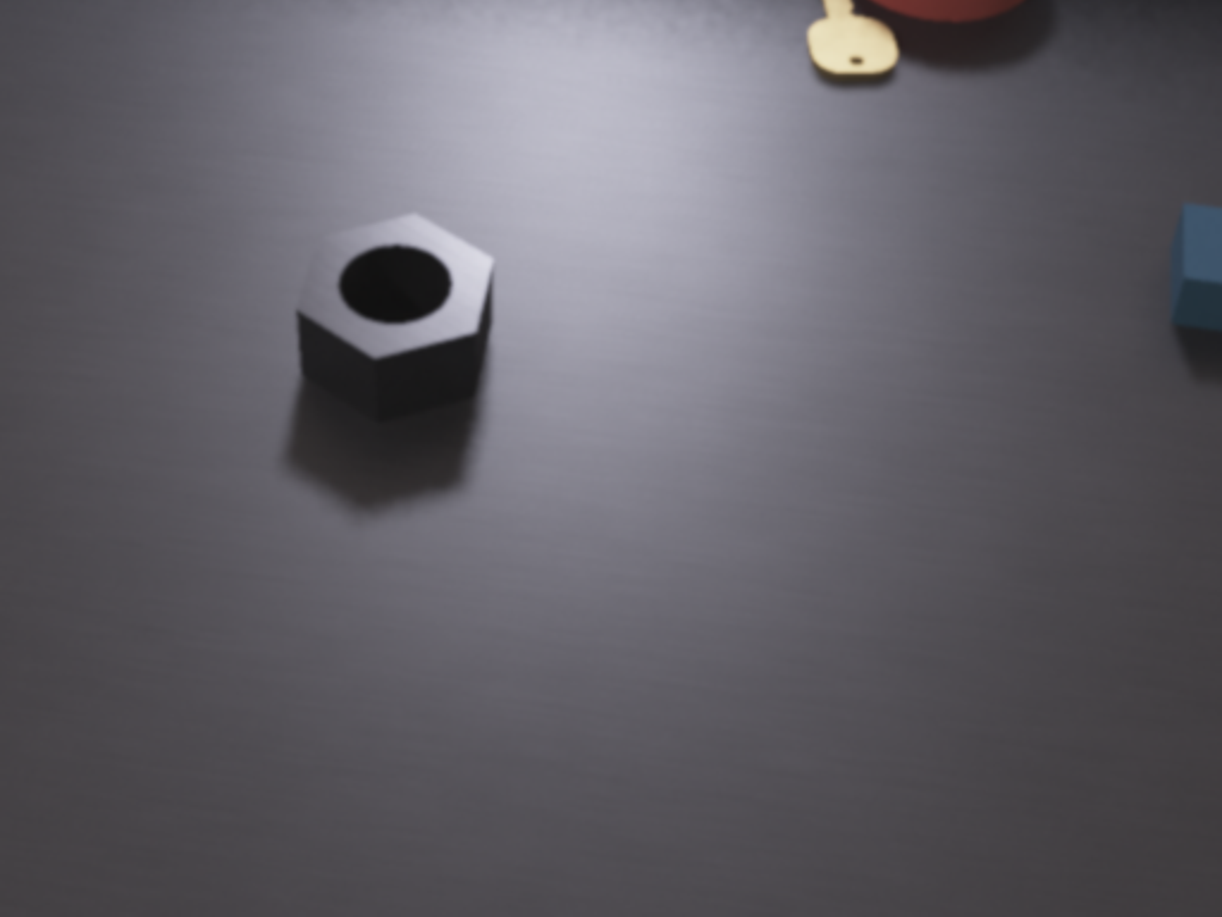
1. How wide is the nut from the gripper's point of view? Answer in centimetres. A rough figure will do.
4
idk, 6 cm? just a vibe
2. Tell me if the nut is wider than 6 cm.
Nope.
